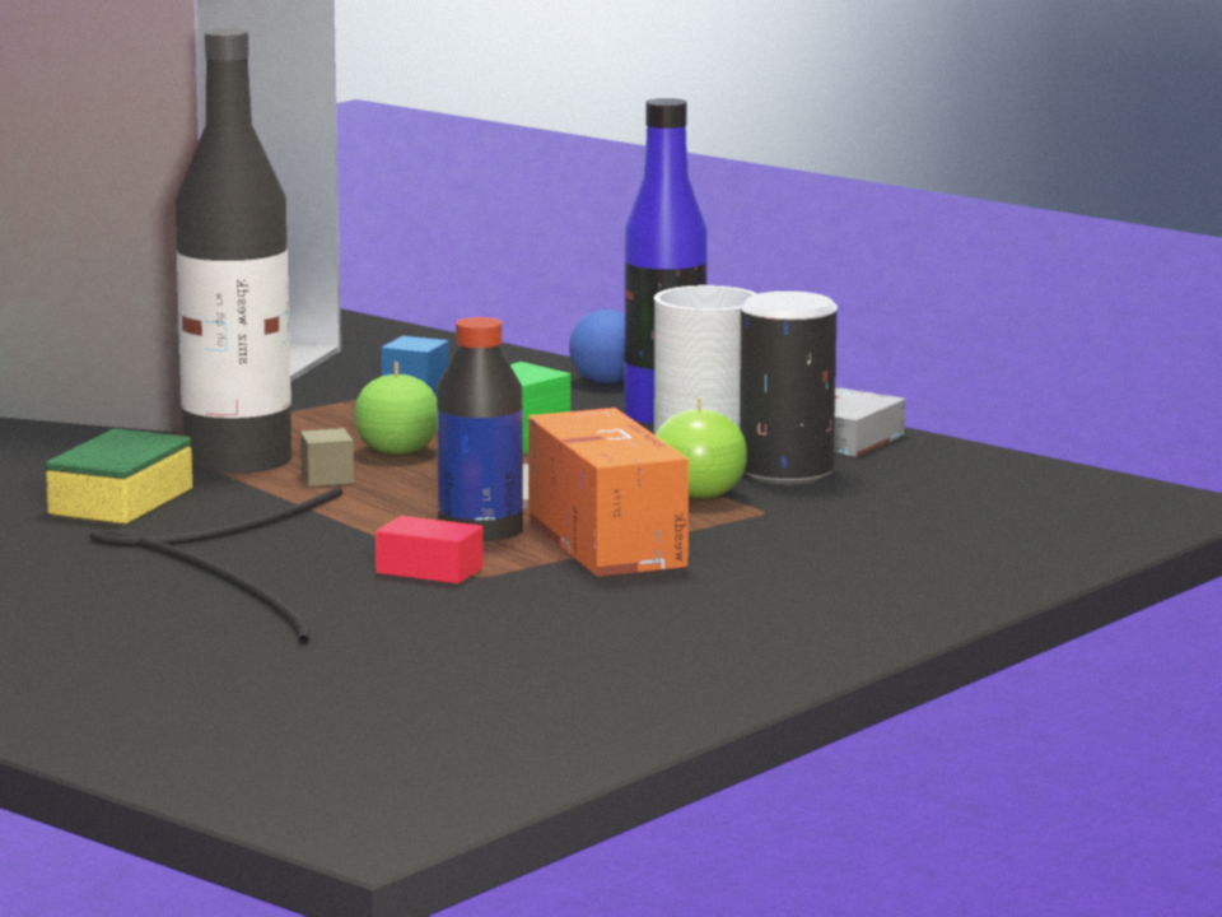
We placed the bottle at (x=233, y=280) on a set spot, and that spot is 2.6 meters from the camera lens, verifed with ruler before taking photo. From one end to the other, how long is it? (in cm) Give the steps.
Depth = 260.0 cm (your figure)
Opposite edges: (225, 28), (238, 472)
Apparent size = sqrt((238 - 225)**2 + (472 - 28)**2) = 444 px
Focal length ~ 3750 px
True size = depth * apparent size / focal length = 260.0 * 444 / 3750 = 30.8 cm
